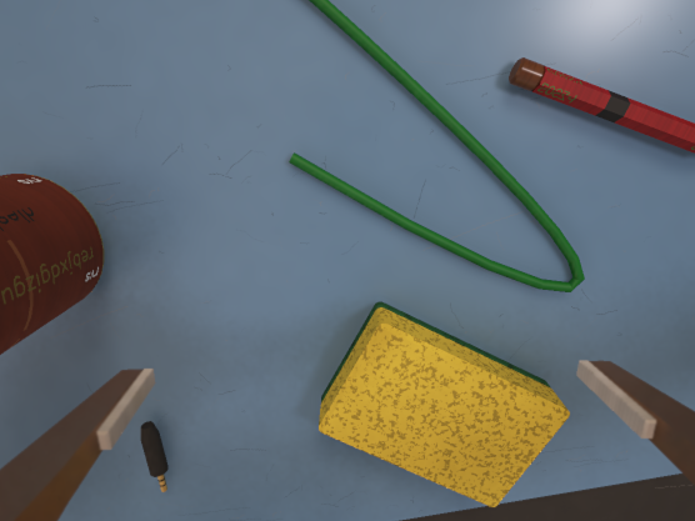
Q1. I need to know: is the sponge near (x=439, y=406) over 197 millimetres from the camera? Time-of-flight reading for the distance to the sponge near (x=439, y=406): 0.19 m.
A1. no

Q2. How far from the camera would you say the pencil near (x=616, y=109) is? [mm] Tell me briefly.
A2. The depth is 169 millimetres.

